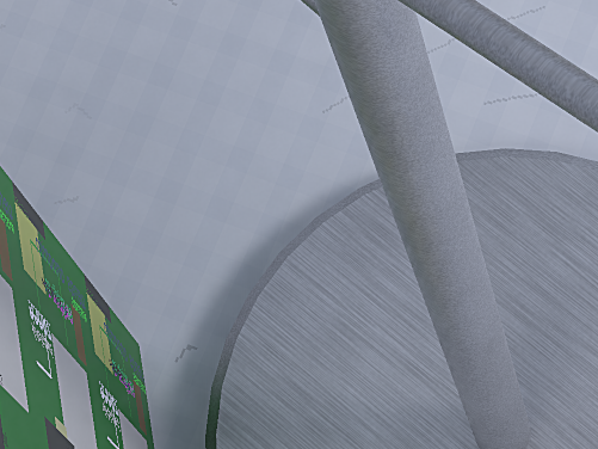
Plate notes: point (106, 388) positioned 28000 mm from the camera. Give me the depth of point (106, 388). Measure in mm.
It looks closer to 606 mm, so I'd double-check that 28000 mm.
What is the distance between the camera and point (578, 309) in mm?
Approximately 638 mm
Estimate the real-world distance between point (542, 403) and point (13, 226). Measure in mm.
Approximately 148 mm
